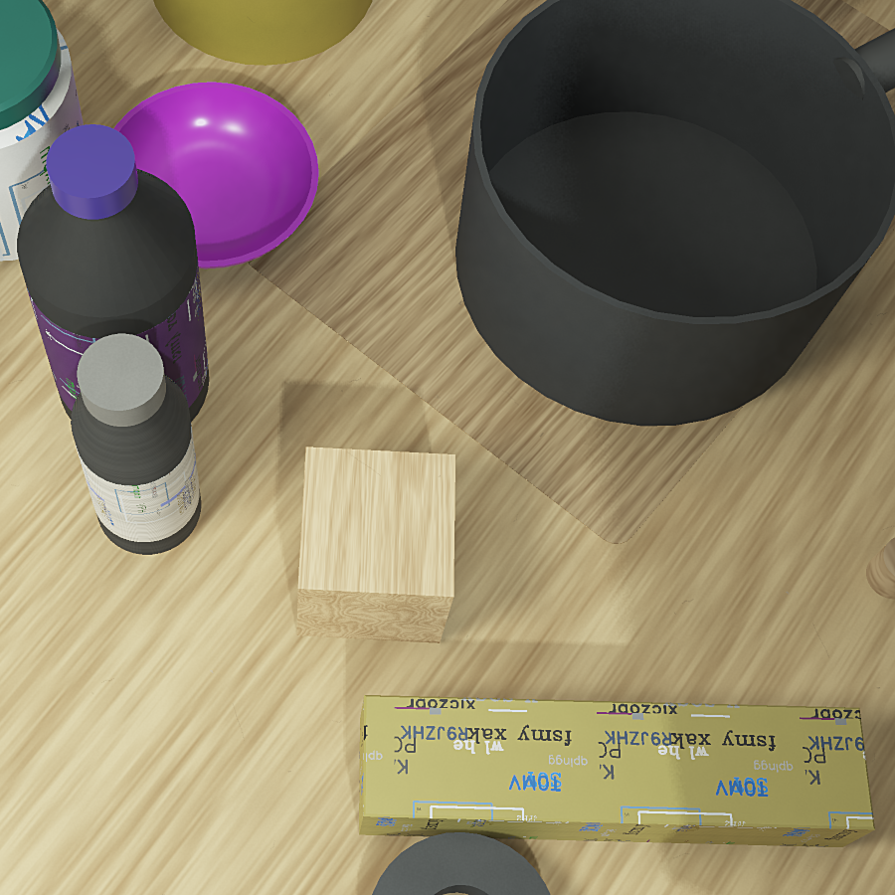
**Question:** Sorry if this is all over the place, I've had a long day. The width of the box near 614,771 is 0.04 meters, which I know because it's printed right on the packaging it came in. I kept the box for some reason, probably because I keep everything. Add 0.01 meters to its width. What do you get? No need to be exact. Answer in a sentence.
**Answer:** It works out to 0.05 meters.

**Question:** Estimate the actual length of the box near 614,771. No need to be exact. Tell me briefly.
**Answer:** 0.14 meters end to end.

